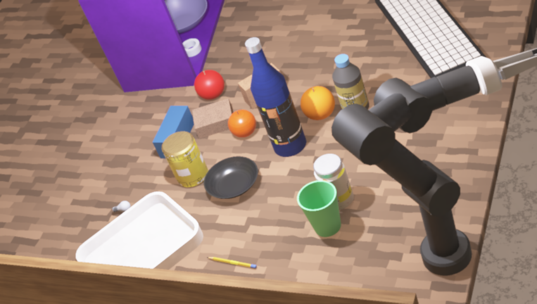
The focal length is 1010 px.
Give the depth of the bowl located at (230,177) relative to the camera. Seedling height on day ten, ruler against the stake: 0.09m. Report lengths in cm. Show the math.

Actual size ≈ 11.7 cm
Edge pixels: (204, 177), (256, 177)
Size in the image = 256 - 204 = 52 px
Distance = focal length * actual size / size in the image = 1010 * 11.7 / 52 = 227.2 cm
